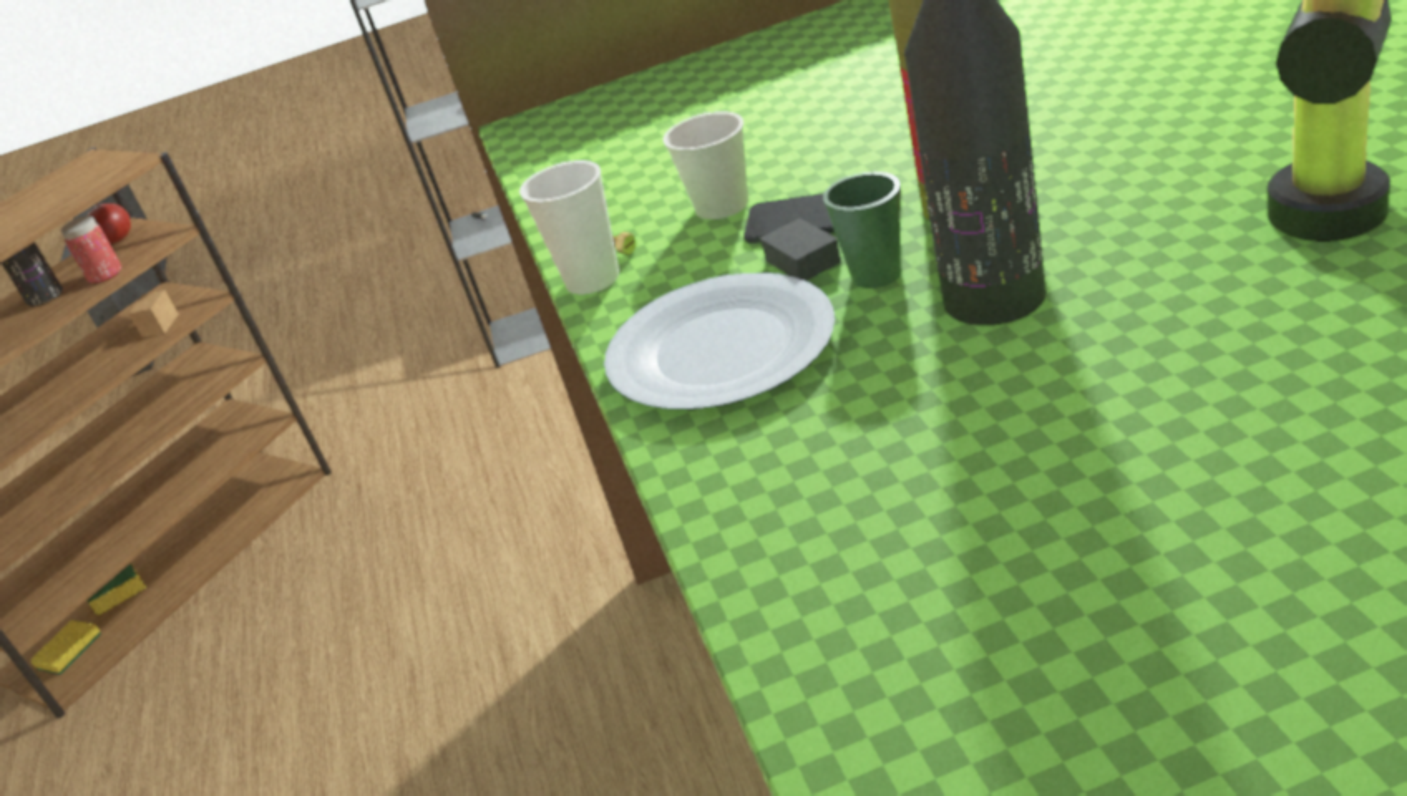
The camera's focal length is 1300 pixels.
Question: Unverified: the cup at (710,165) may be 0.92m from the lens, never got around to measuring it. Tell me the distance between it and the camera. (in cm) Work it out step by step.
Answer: Actual size ≈ 7.2 cm
Endpoints: (676, 169), (746, 162)
Size in the image = √((746 - 676)² + (169 - 162)²) = 70 px
Depth = focal length · actual size / size in the image = 1300 · 7.2 / 70 = 133.7 cm
